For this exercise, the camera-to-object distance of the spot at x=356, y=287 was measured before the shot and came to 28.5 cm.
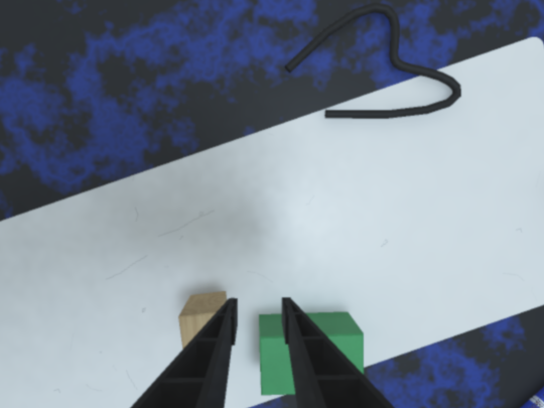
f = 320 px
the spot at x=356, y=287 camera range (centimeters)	28.5
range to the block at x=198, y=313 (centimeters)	23.3
